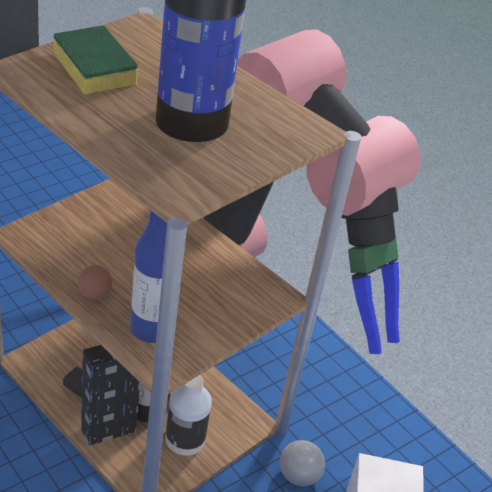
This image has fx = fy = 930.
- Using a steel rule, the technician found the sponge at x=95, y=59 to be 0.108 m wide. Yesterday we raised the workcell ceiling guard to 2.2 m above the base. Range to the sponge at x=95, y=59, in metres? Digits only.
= 1.514
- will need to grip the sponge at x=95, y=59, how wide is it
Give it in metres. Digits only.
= 0.108
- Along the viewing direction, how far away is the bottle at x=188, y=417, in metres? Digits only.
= 1.78
